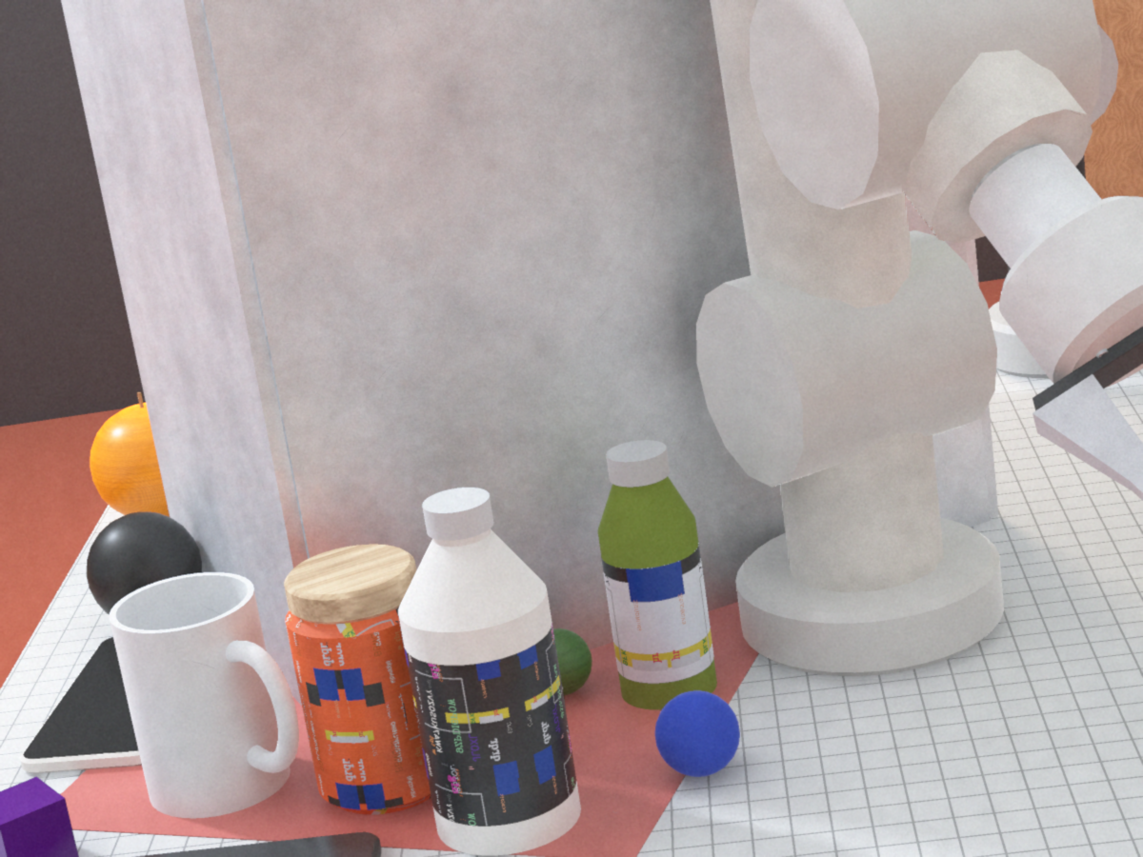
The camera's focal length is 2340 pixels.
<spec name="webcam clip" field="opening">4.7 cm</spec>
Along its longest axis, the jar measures 13 cm.
